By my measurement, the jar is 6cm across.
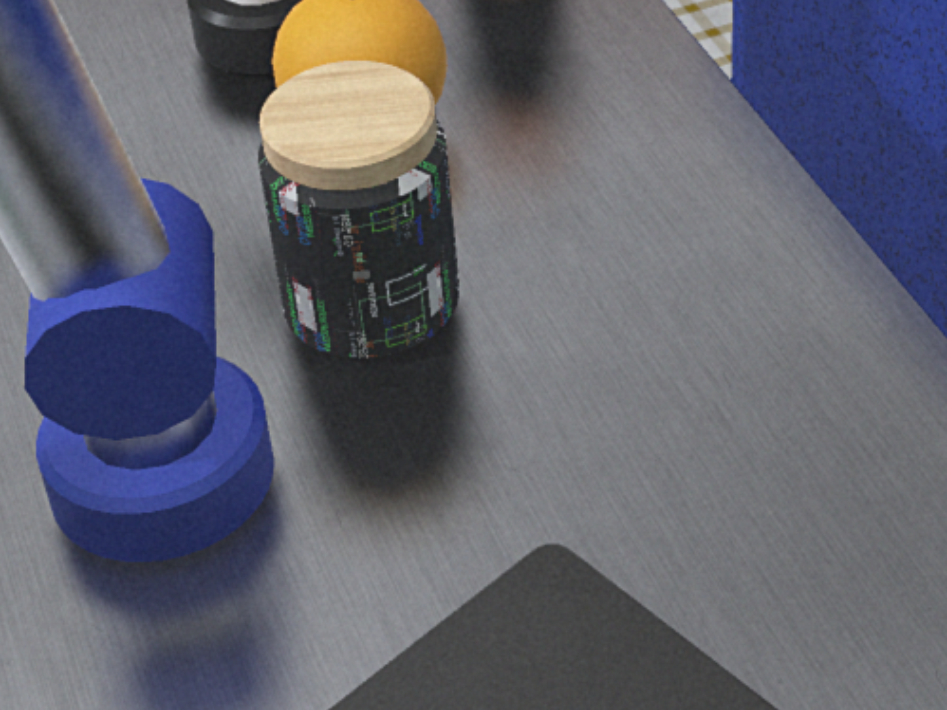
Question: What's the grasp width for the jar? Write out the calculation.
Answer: Actual span ≈ 6.0 cm (your figure)
There's nothing to calculate: the width is 6.0 cm.
